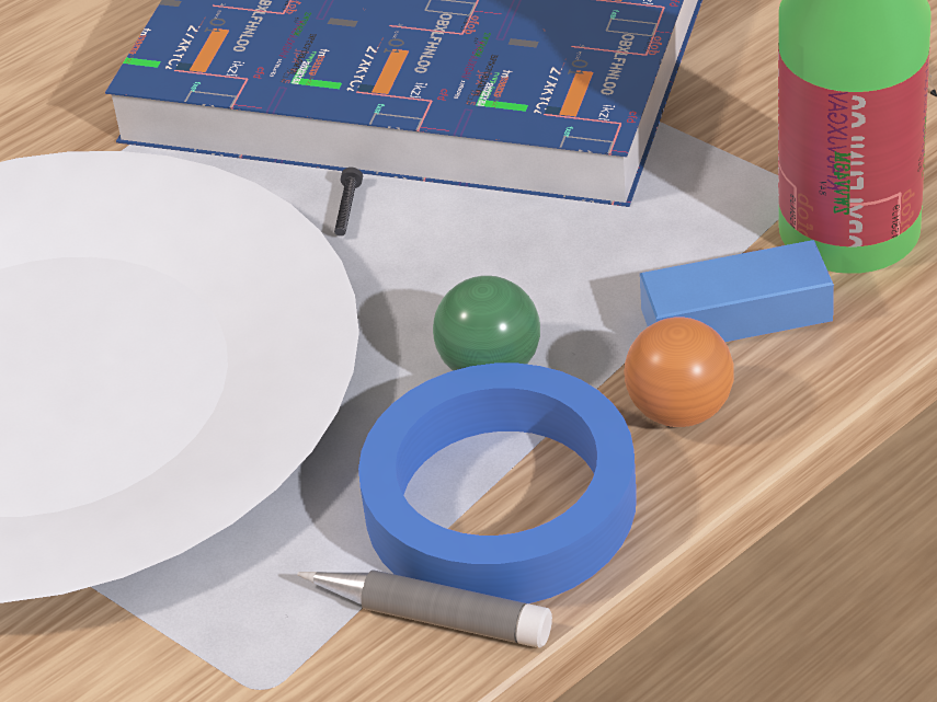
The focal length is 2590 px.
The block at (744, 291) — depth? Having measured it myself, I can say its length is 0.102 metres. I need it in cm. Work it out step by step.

True size ≈ 10.2 cm (given)
Opposite edges: (643, 314), (830, 279)
Size in the image = √((830 - 643)² + (314 - 279)²) = 190 px
Distance = focal length × true size / size in the image = 2590 × 10.2 / 190 = 139.0 cm
